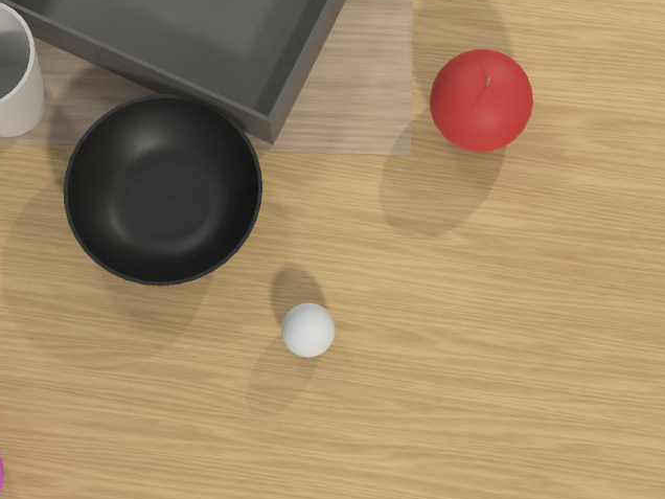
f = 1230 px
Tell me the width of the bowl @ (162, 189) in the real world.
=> approx. 0.146m
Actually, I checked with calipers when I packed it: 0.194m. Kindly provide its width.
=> 0.194m
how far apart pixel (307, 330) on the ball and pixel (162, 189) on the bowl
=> approx. 0.218m
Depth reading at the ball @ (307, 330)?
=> approx. 1.177m
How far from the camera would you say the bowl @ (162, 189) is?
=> approx. 1.256m
